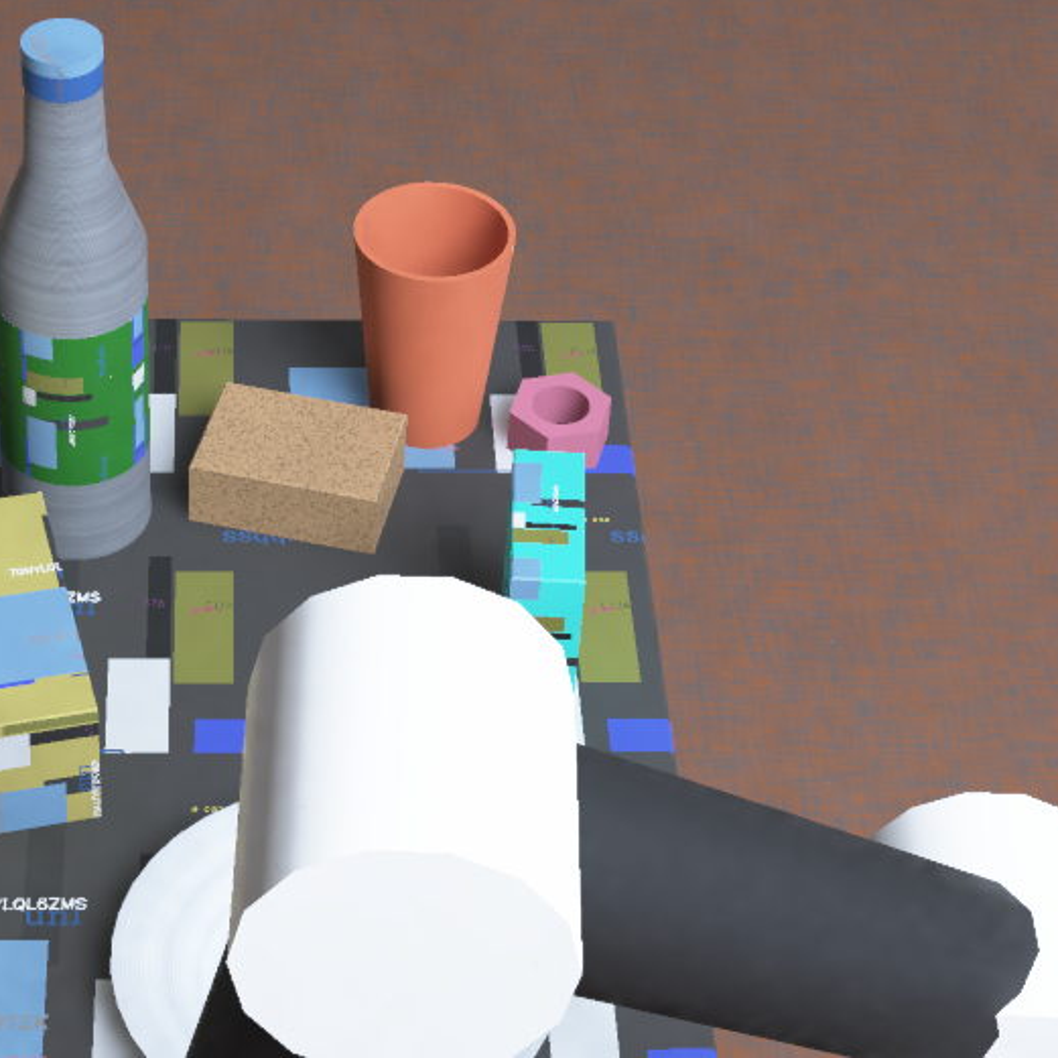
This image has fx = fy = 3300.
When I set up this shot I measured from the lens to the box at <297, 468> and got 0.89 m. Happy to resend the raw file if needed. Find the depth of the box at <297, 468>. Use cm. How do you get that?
Distance from the camera = 89.0 cm (given)
So the depth is 89.0 cm.
